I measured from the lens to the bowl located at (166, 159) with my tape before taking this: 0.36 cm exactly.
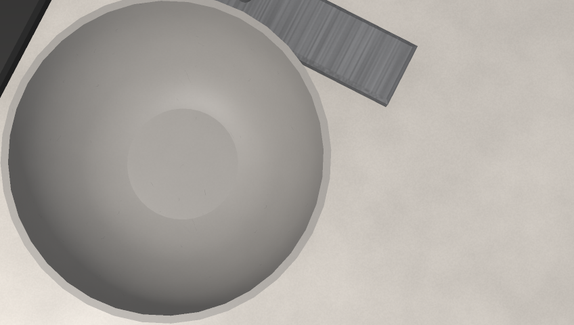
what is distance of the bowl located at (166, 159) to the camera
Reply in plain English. I think there's been a mix-up: it looks like 0.357 metres, not 0.36 cm.
